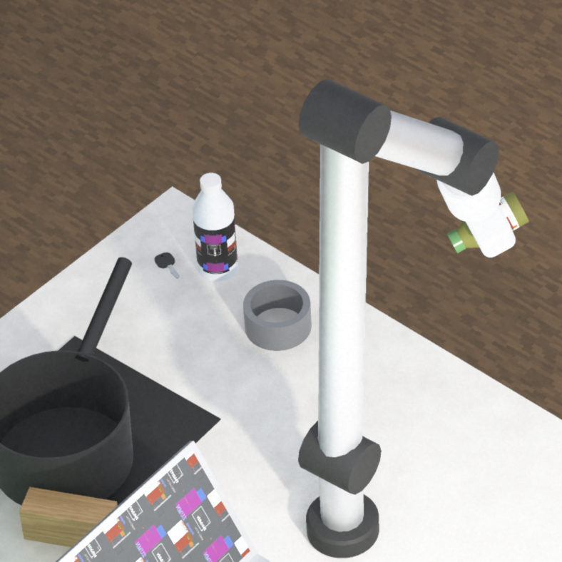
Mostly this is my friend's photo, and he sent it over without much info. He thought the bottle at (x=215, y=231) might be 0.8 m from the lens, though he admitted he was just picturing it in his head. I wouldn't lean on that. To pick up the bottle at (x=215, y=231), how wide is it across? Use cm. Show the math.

Depth ≈ 403.0 cm
Edges: (194, 229), (235, 225)
Apparent span = √((235 − 194)² + (229 − 225)²) = 41 px
Focal length ≈ 2770 px
Physical span = depth × apparent span / focal length = 403.0 × 41 / 2770 = 6.0 cm
